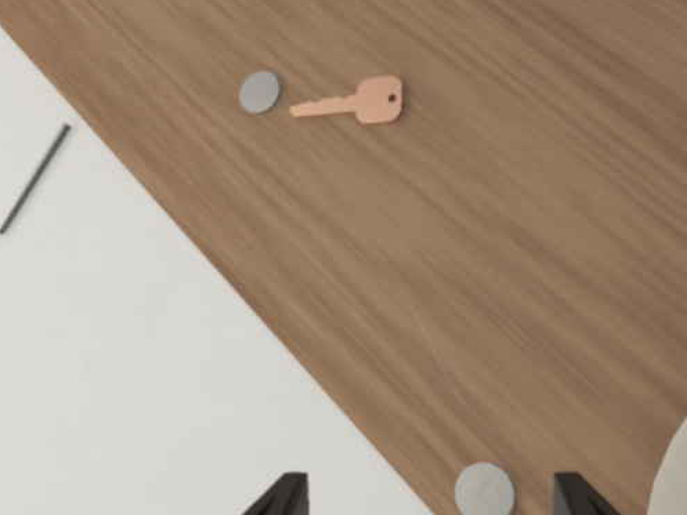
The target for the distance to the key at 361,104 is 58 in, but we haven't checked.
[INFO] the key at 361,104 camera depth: 11.4 in
